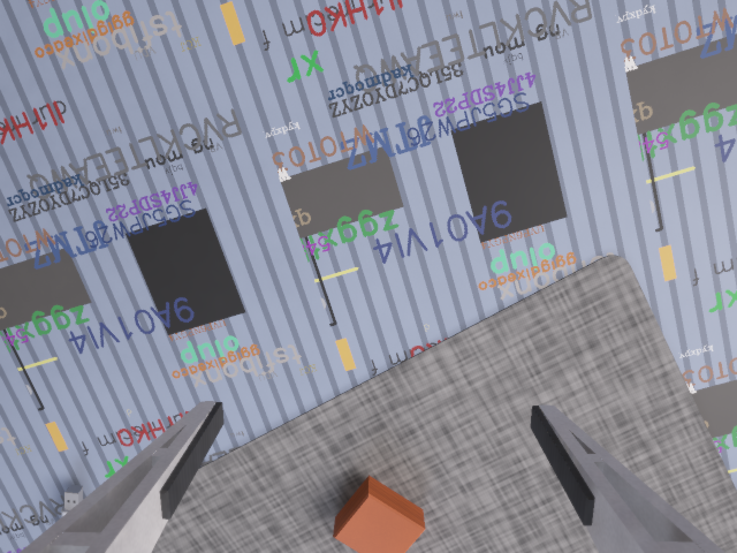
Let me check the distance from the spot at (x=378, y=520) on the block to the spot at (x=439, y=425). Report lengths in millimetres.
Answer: 62 mm
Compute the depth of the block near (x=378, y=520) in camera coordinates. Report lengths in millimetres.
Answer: 297 mm
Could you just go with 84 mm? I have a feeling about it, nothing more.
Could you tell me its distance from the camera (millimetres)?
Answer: 297 mm
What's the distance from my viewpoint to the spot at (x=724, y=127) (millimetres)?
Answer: 262 mm
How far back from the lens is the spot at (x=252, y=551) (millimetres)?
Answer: 326 mm
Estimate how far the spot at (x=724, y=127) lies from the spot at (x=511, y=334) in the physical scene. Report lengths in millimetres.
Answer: 145 mm
